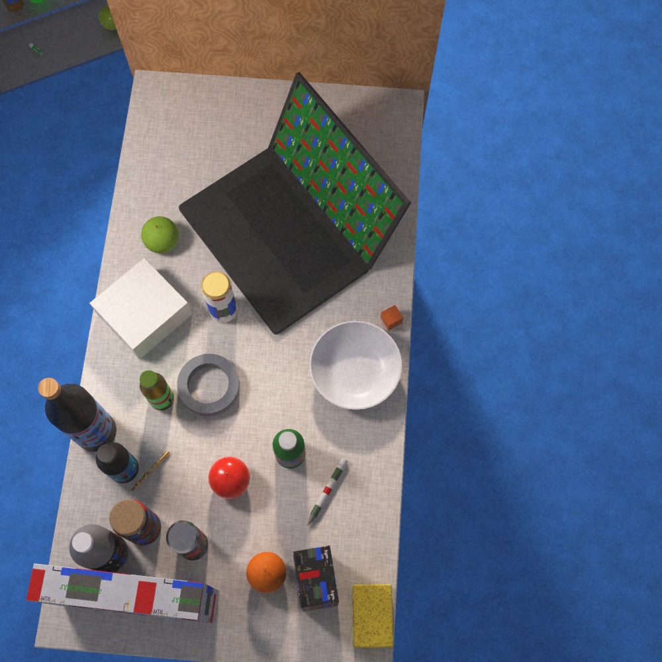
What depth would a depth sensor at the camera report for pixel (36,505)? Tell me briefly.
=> Around 2.5 metres.
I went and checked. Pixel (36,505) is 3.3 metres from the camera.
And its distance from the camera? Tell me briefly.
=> Based on your figure, 3.3 metres.
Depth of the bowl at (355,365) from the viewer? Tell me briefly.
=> Depth: 2.3 metres.
